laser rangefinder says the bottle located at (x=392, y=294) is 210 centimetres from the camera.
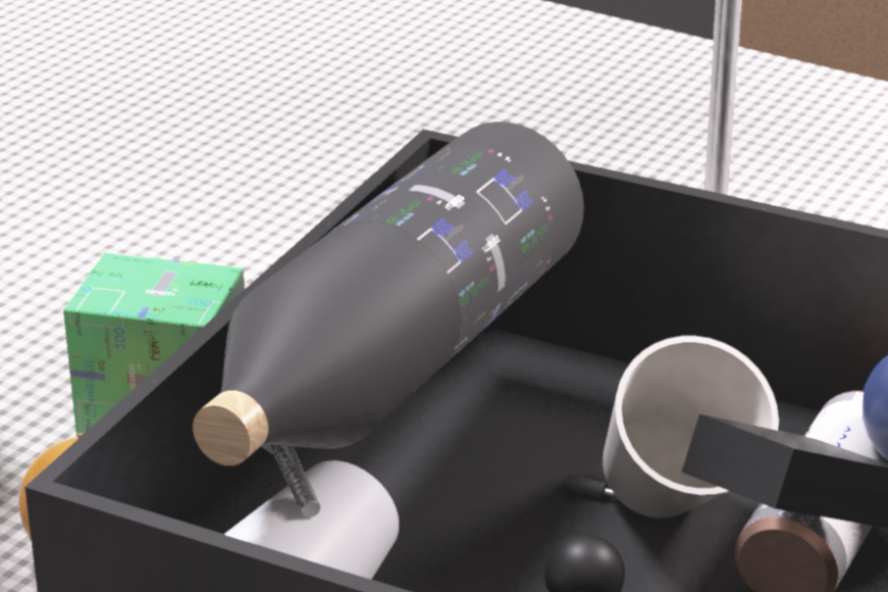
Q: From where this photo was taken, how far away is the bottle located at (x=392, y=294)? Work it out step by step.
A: Depth ~ 210.0 cm (given)
No estimate is needed, so the answer is 210.0 cm.
